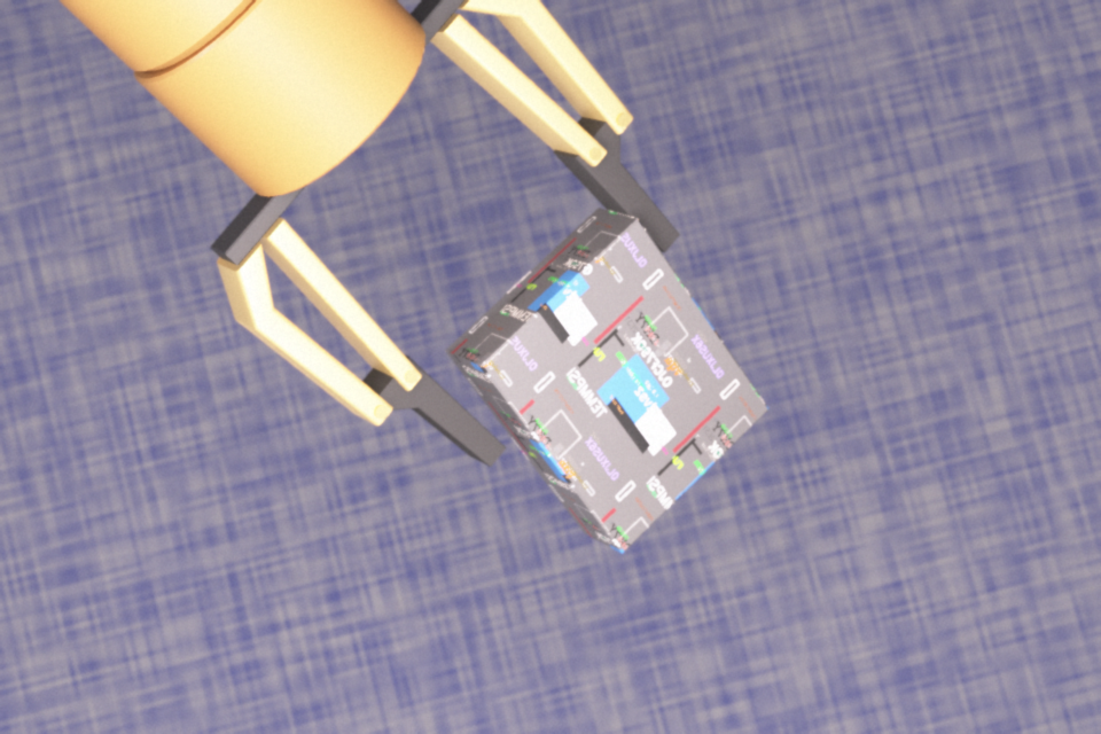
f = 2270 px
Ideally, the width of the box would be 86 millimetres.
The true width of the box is 78 millimetres.
